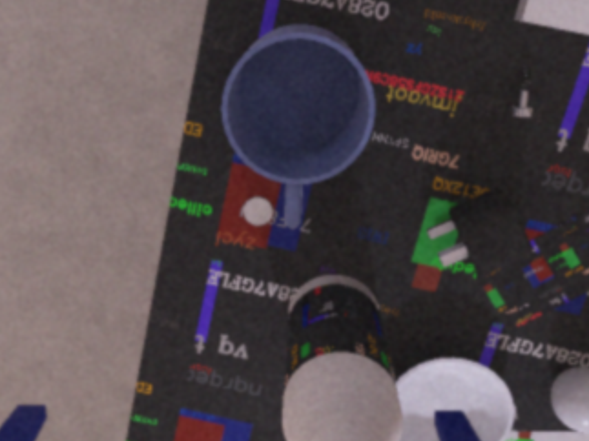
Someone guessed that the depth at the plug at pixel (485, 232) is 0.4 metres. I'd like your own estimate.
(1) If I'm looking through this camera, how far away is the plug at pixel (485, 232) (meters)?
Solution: 0.441 metres
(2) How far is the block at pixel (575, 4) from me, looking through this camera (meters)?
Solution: 0.421 metres
